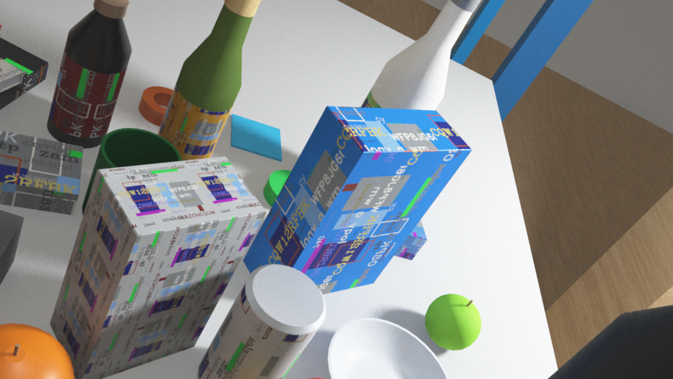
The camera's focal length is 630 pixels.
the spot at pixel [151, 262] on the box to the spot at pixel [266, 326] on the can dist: 9.4 centimetres.
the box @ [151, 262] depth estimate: 41.4 centimetres.
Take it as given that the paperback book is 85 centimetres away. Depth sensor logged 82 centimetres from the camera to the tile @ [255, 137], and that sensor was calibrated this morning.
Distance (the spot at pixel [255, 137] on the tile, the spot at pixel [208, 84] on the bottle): 22.5 centimetres.
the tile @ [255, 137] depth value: 82 centimetres.
